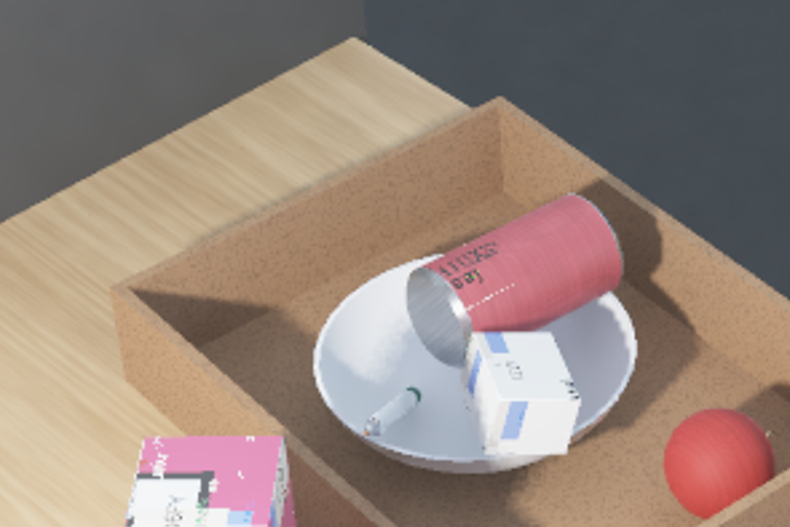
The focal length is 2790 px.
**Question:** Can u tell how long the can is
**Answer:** 0.13m

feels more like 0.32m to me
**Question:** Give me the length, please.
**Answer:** 0.13m

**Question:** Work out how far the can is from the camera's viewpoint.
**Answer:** 1.65m

